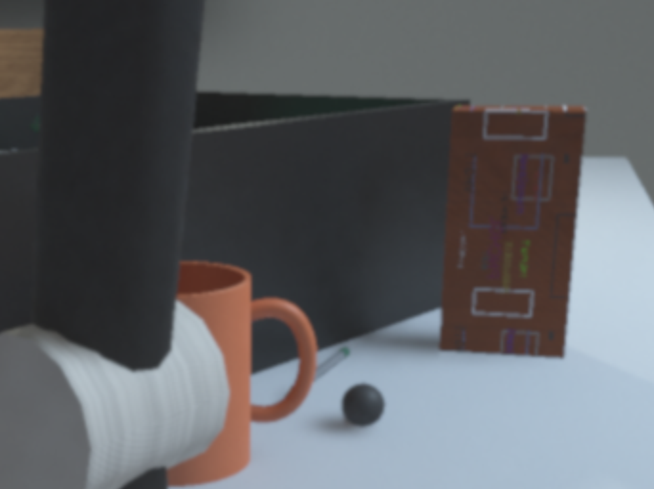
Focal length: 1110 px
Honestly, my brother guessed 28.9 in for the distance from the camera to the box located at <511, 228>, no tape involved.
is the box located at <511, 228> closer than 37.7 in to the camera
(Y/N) Y
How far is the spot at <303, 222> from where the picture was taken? about 31.2 in
